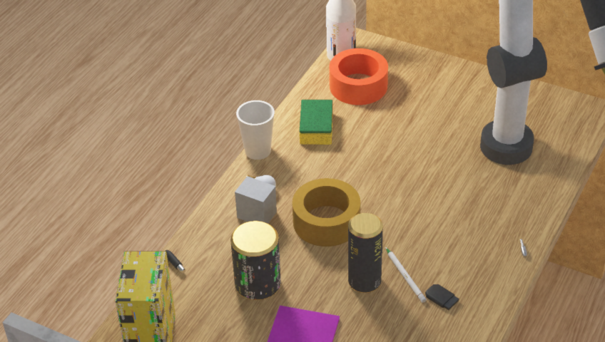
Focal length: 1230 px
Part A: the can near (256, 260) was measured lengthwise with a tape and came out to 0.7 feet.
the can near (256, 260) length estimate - 0.7 feet
